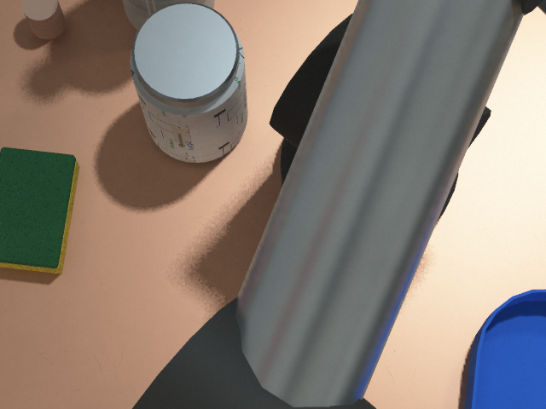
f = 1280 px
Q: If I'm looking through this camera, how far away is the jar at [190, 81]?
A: 0.889 m.
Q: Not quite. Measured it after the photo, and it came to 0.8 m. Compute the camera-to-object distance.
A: 0.8 m.
